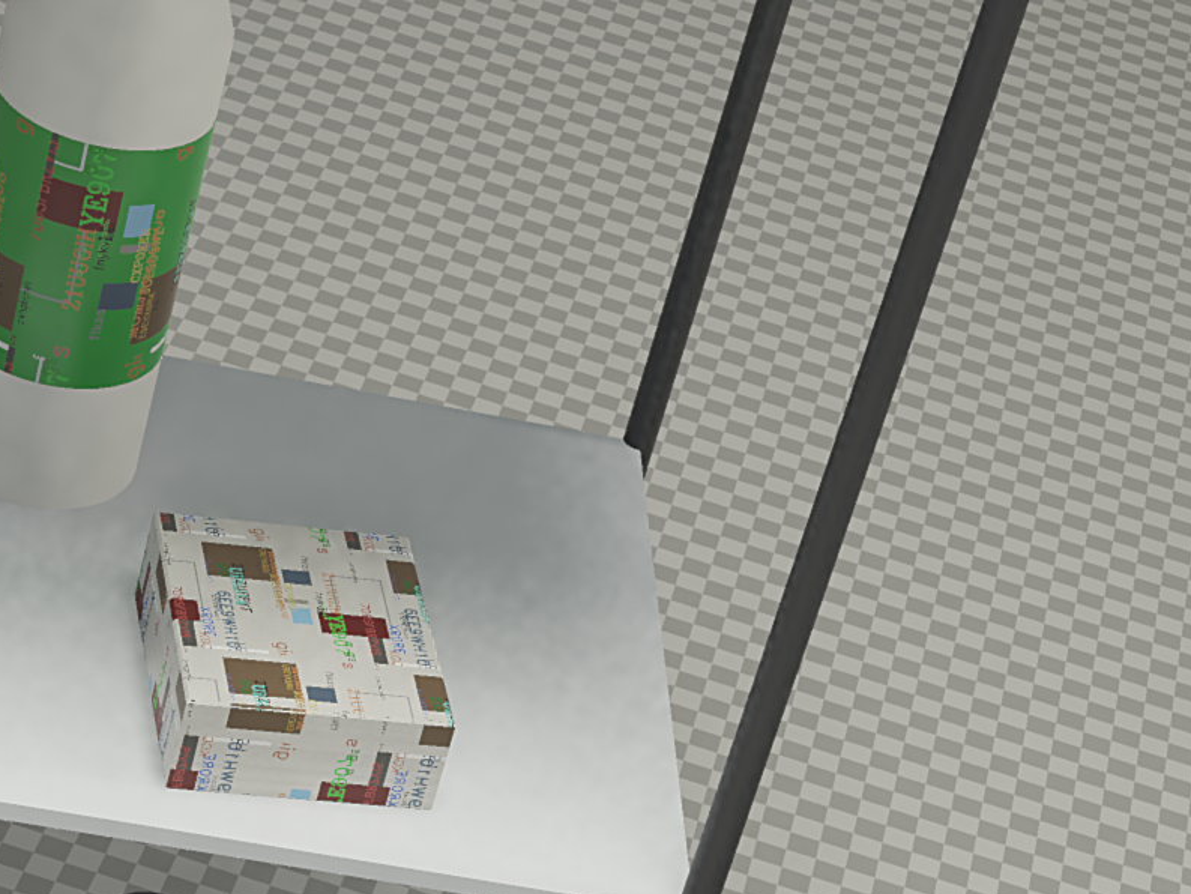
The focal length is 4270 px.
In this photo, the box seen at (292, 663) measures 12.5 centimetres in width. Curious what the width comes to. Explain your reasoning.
Actual size = 12.5 cm (from the question)
So the width is 12.5 cm.
